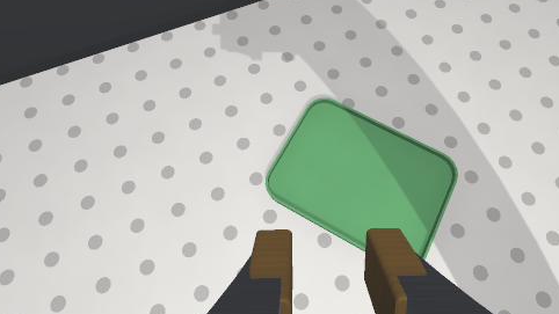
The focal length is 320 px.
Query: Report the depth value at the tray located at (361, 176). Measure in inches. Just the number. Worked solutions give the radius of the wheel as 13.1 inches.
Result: 15.5
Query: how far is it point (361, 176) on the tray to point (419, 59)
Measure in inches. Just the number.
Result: 7.6
